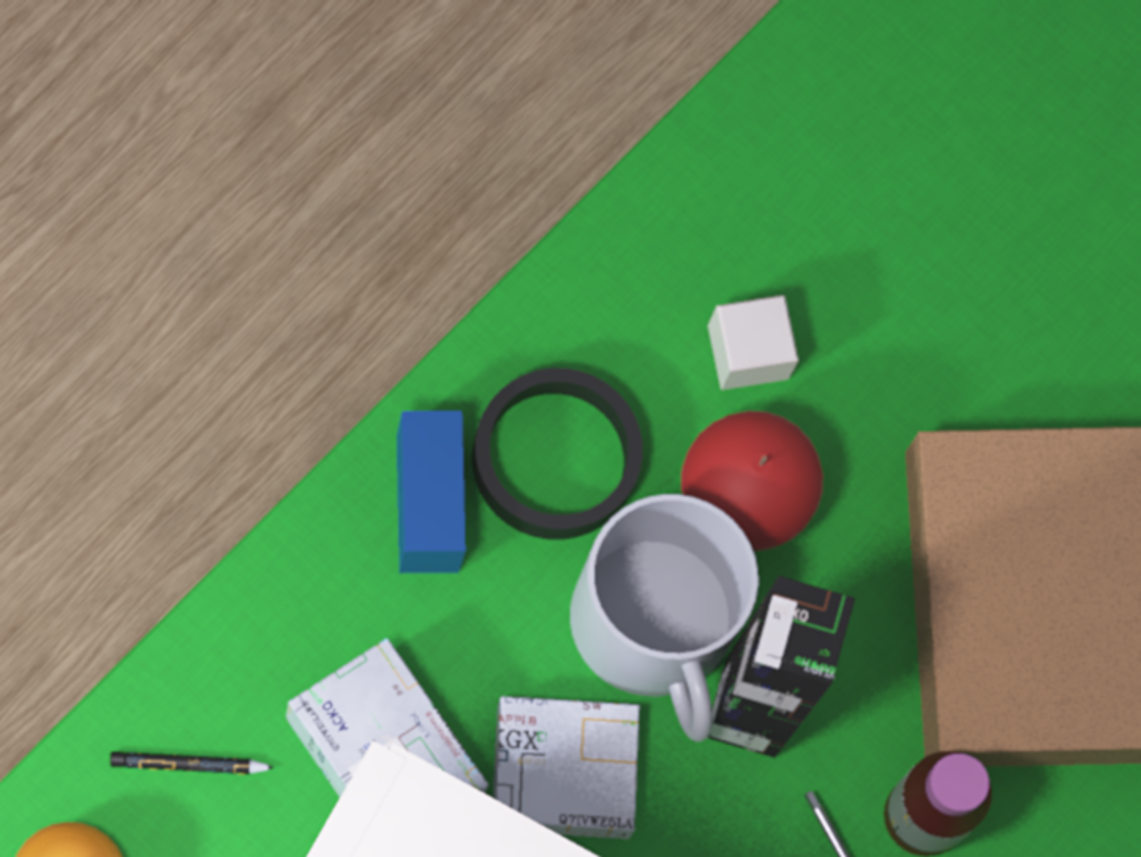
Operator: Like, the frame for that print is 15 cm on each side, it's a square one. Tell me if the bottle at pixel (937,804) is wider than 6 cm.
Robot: Nope.
